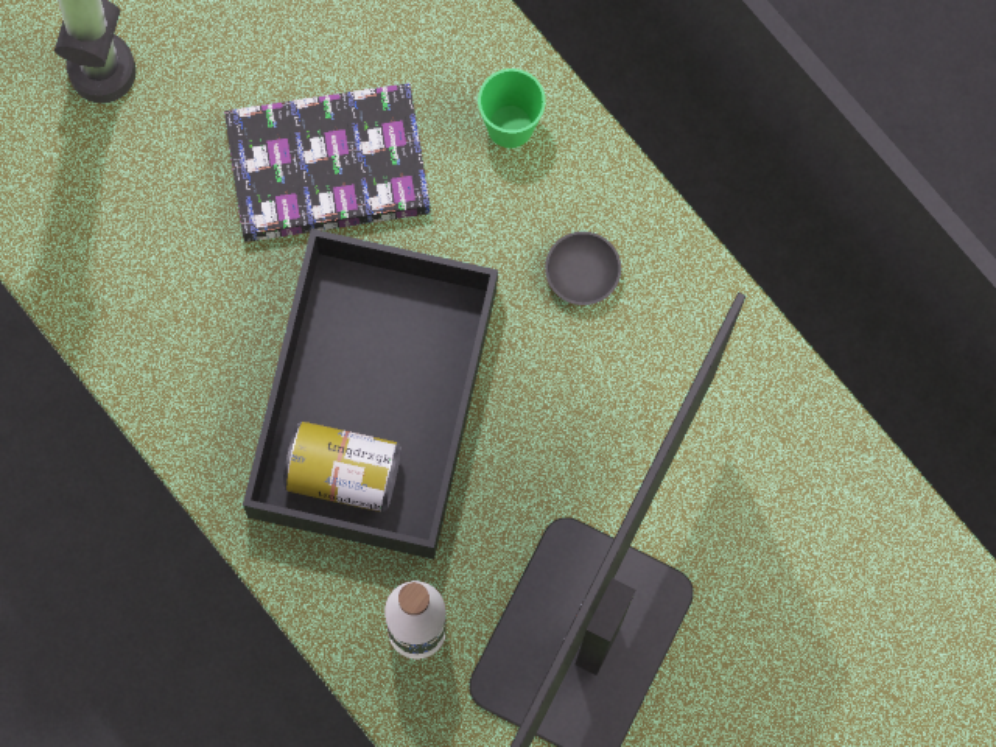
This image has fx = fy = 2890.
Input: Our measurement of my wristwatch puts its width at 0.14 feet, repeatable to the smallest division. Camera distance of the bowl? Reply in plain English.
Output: Depth: 10.1 feet.
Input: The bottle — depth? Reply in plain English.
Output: It's about 9.2 feet away.
